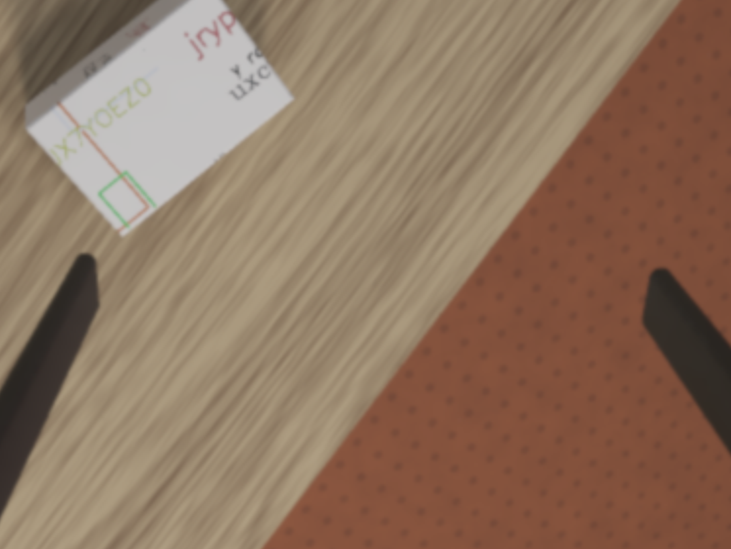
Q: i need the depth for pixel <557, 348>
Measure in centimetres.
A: approximately 132.8 centimeters
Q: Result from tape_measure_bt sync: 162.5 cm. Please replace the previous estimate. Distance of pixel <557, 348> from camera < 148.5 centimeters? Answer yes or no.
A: no
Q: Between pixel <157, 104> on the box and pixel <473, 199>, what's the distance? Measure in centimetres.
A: approximately 17.8 centimeters
